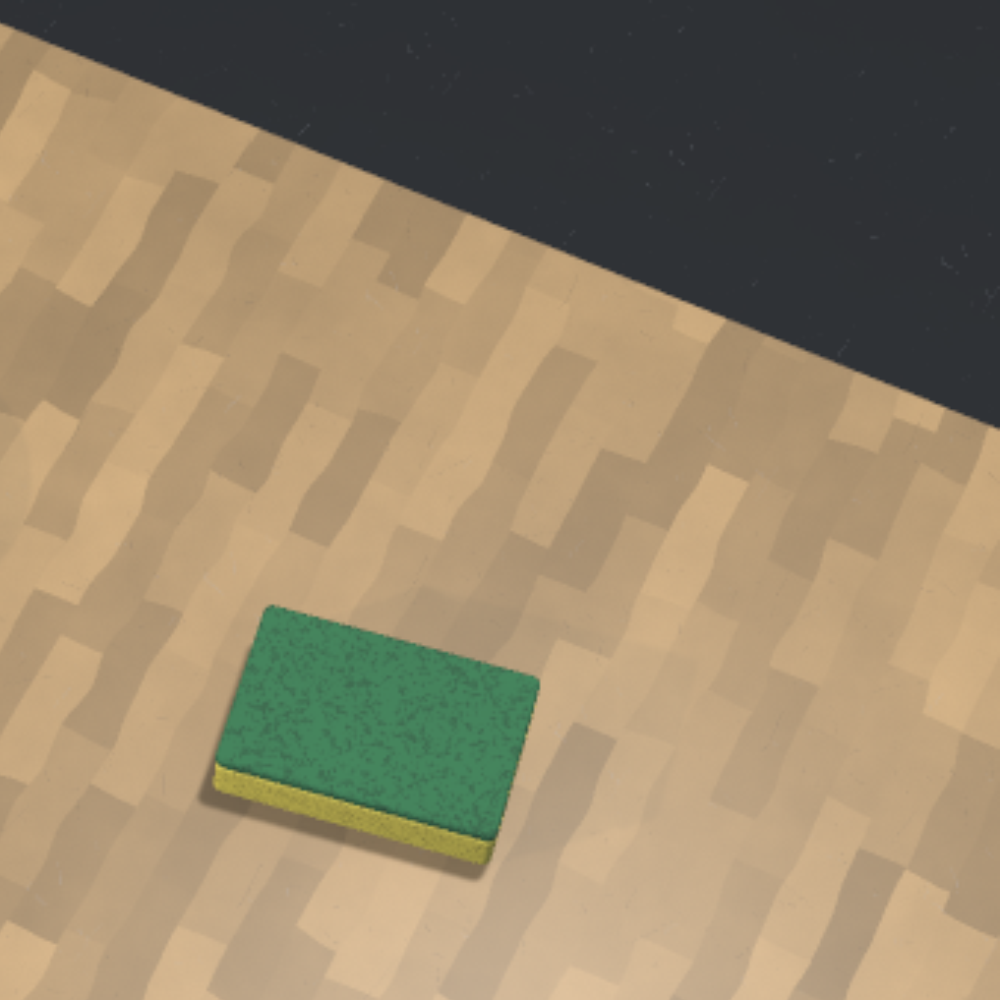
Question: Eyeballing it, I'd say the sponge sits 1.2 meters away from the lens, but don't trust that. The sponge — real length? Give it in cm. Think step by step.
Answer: Depth ≈ 132.1 cm
Endpoints: (236, 694), (514, 772)
Apparent span = √((514 − 236)² + (772 − 694)²) = 289 px
Focal length ≈ 3430 px
True span = depth × apparent span ÷ focal length = 132.1 × 289 ÷ 3430 = 11.1 cm
